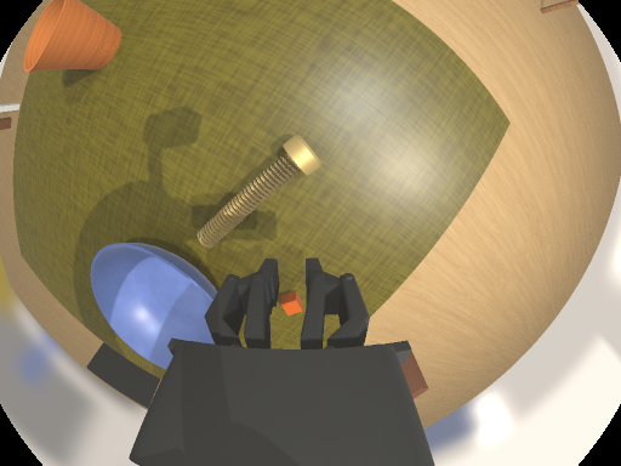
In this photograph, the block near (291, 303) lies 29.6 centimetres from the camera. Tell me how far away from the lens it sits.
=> 29.6 centimetres
